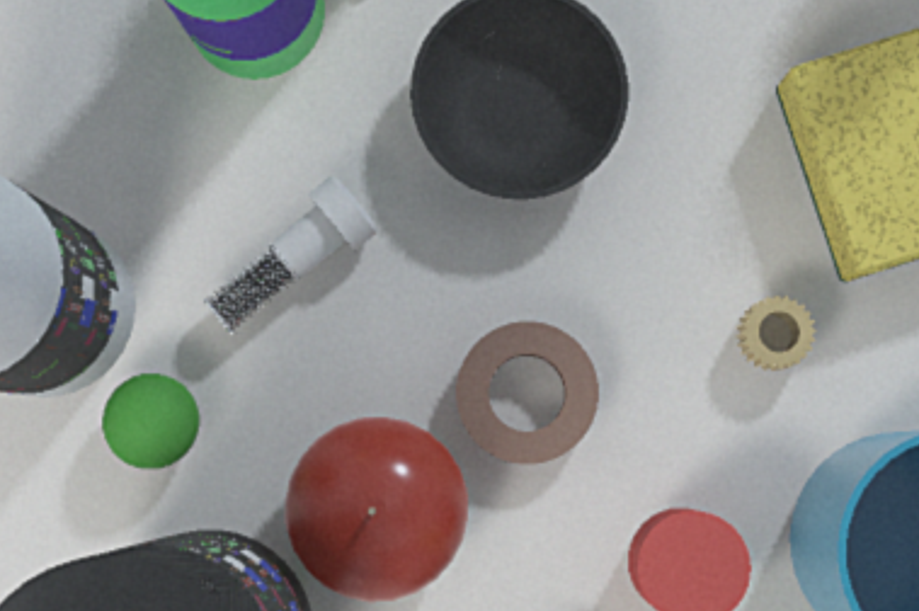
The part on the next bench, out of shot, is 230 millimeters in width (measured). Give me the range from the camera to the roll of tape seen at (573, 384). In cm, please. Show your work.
True size ≈ 5.8 cm
Opposite edges: (457, 392), (597, 392)
Apparent size = 597 - 457 = 140 px
Focal length ≈ 1970 px
Depth = focal length · true size / apparent size = 1970 · 5.8 / 140 = 81.6 cm
